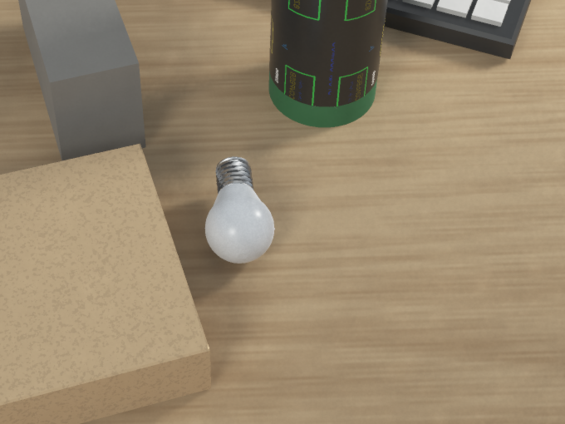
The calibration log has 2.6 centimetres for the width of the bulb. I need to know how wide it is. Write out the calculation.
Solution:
Physical size = 2.6 cm, as given
So the width is 2.6 cm.
